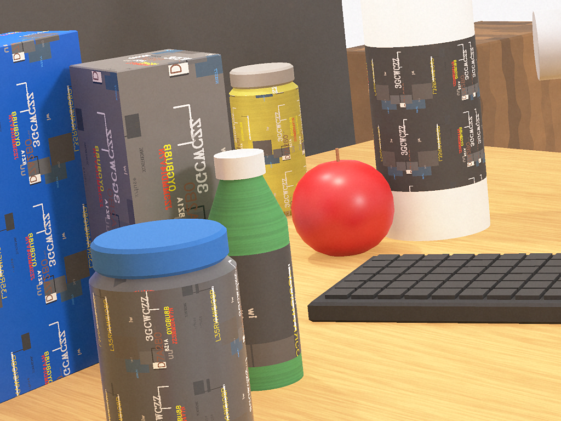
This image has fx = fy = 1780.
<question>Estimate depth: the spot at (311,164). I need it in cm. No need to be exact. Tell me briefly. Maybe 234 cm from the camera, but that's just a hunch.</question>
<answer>180 cm, roughly.</answer>
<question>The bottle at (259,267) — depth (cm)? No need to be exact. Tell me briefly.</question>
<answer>It's 105 cm away.</answer>
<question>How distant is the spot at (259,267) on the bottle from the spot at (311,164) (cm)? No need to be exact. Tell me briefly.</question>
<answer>They're about 75 cm apart.</answer>
